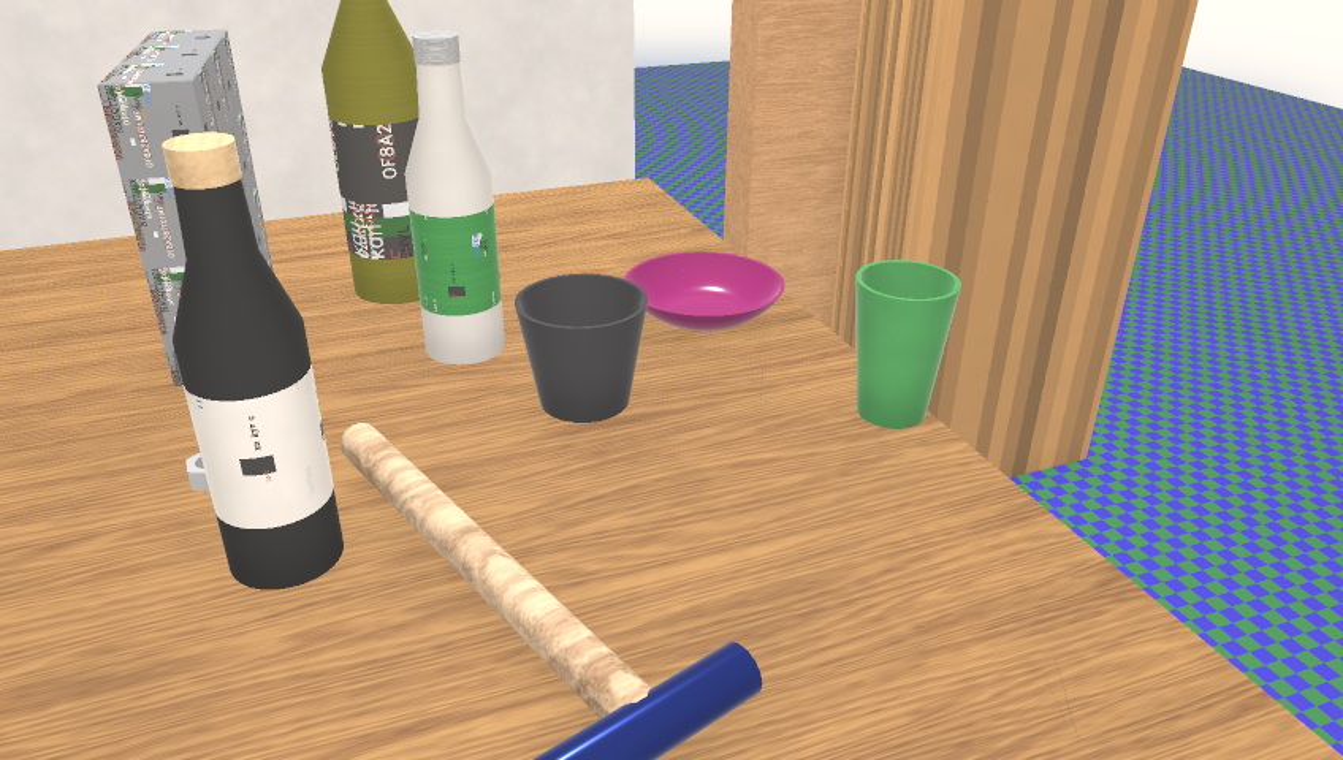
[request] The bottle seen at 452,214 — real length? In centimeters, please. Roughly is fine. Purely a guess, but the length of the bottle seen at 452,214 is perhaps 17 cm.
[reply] Roughly 23 cm.
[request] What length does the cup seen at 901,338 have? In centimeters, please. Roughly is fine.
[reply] Roughly 11 cm.
